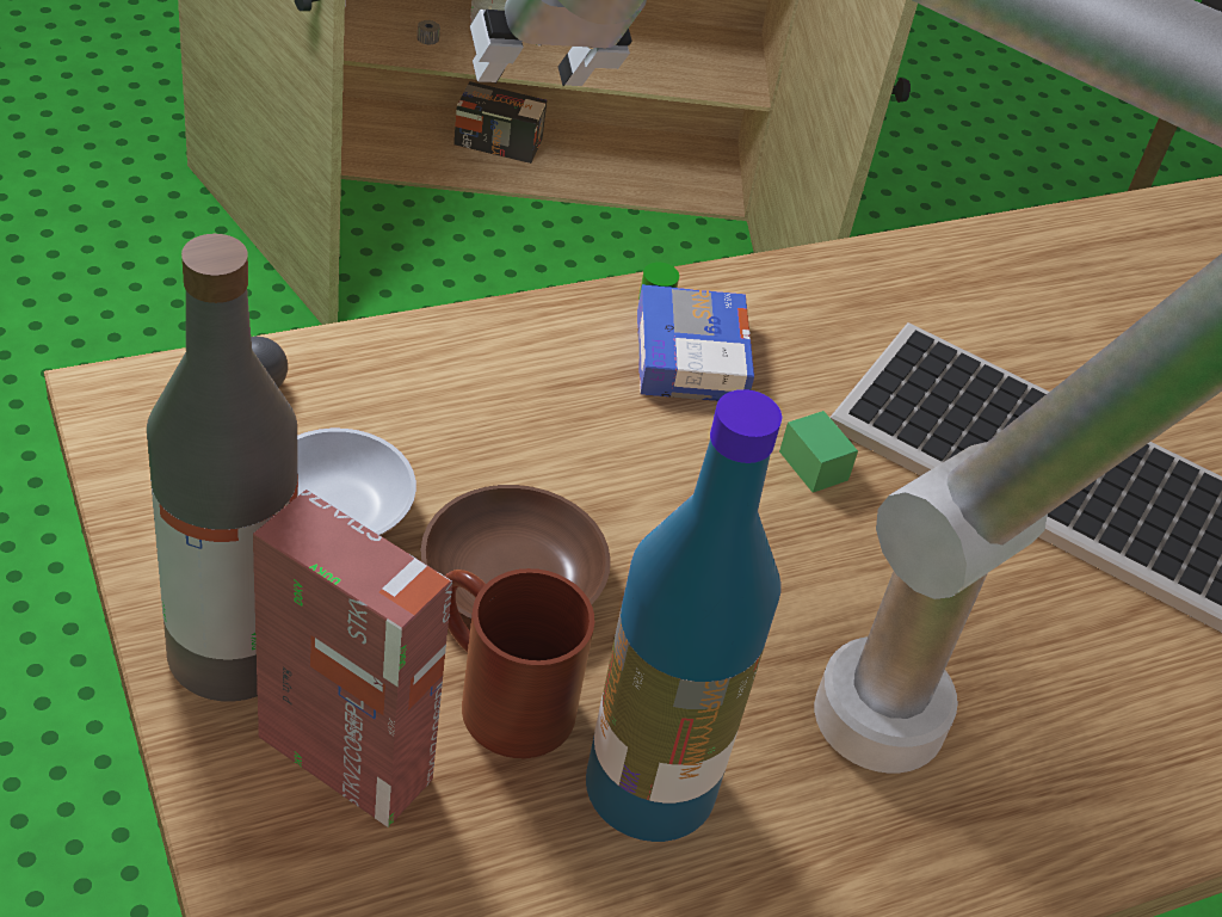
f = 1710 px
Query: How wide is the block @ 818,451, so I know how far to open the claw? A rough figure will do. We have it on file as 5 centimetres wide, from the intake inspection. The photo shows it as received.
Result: 5 centimetres
